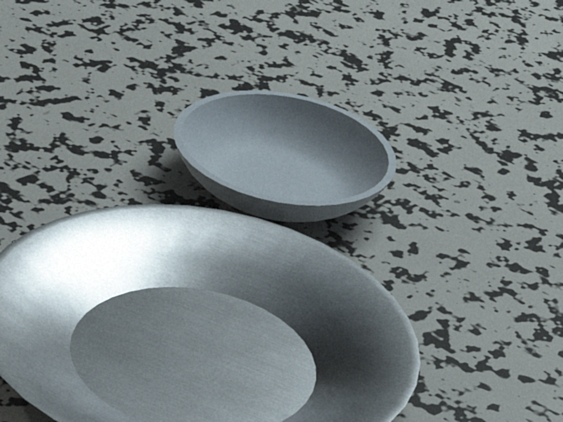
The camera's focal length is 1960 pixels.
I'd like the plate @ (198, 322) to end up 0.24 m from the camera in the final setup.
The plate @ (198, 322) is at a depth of 0.66 m.
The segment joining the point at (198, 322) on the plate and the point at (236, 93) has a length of 0.14 m.
